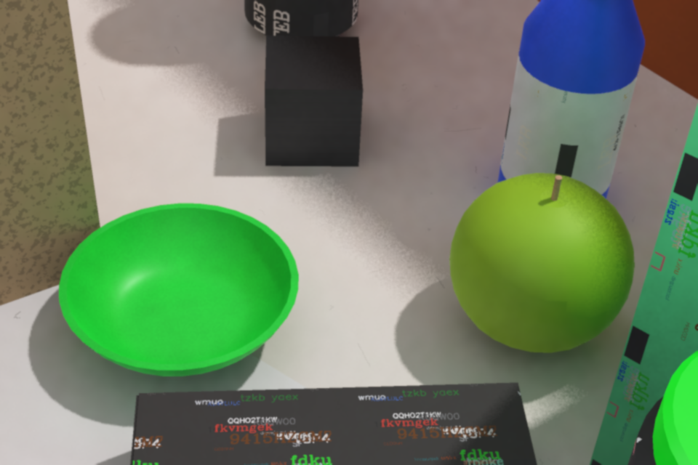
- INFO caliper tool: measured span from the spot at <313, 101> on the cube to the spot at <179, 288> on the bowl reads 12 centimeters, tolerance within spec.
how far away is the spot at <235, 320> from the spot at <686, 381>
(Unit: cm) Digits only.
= 23.9
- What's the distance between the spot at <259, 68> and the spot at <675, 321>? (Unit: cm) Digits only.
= 34.2
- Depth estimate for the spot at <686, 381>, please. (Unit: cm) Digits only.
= 31.3
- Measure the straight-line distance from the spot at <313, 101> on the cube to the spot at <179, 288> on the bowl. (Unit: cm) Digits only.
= 12
